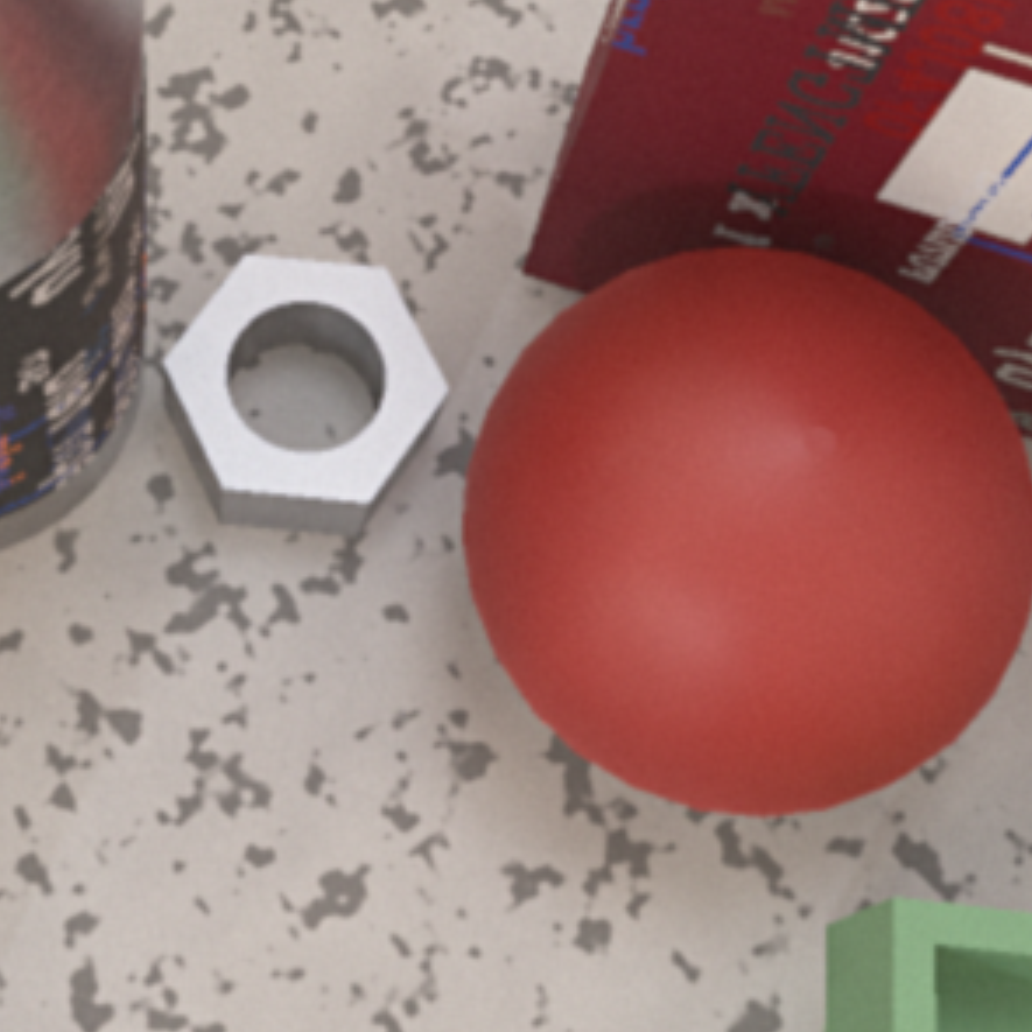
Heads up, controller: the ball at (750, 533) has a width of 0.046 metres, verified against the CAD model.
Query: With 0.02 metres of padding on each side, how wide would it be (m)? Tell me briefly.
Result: That comes to 0.086 metres.
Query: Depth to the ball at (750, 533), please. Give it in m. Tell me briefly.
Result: 0.175 metres from the camera.
